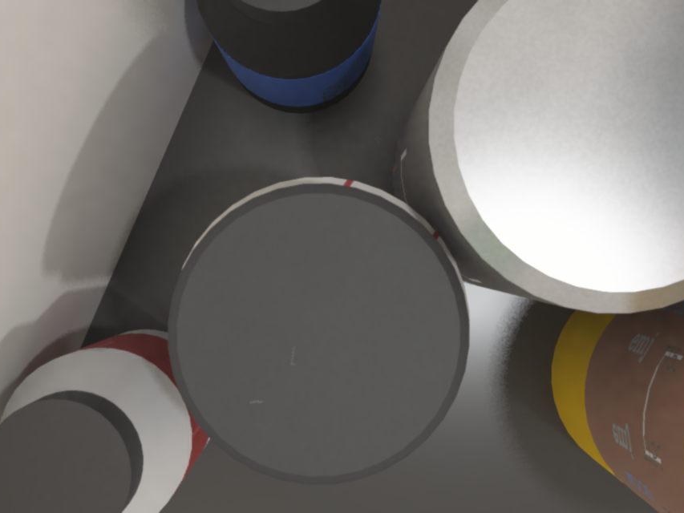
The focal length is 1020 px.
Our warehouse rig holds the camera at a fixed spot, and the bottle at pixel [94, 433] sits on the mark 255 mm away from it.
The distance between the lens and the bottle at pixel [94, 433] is 255 mm.
